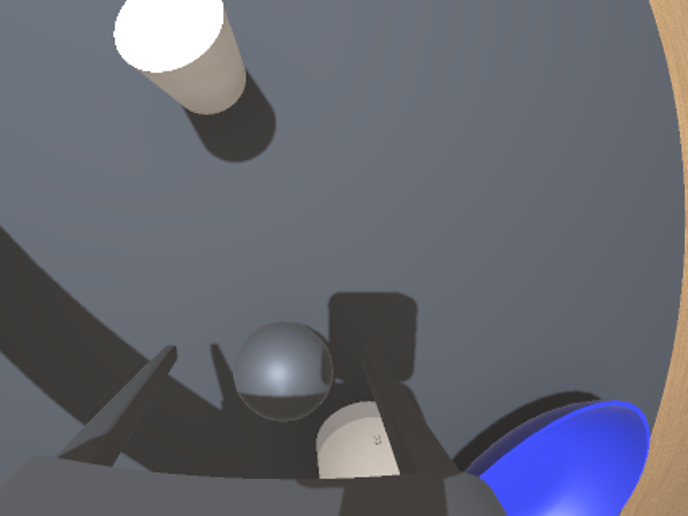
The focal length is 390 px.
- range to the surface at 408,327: 7.3 inches
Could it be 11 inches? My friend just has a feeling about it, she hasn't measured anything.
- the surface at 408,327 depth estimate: 7.3 inches
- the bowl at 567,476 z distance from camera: 8.8 inches
